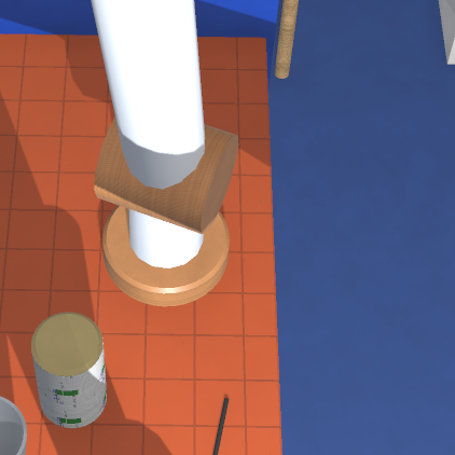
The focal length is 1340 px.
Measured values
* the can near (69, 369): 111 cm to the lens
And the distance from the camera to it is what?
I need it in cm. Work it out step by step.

Depth ≈ 111.0 cm (given)
There's nothing to calculate: the depth is 111.0 cm.
